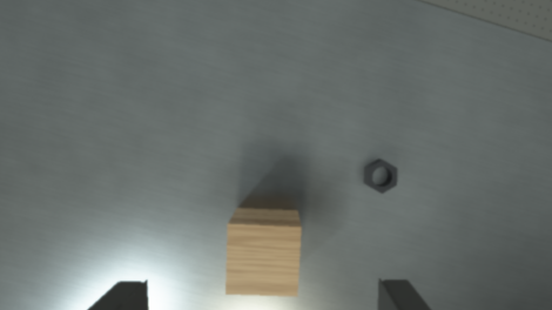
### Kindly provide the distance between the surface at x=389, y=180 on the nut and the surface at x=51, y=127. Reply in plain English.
Straight-line distance, the surface at x=389, y=180 on the nut to the surface at x=51, y=127: 22 cm.

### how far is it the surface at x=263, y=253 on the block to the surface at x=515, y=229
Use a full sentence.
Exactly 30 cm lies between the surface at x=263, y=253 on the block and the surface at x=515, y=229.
As the crow flies, the surface at x=263, y=253 on the block to the surface at x=515, y=229 is 30 cm.

